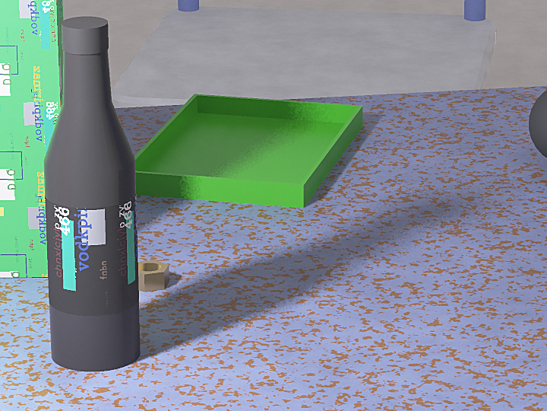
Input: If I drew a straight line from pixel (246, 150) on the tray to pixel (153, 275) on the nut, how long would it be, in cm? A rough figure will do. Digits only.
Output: 31
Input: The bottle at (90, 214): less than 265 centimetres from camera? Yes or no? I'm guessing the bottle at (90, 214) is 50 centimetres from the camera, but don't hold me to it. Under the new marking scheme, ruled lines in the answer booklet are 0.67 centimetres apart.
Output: Yes.
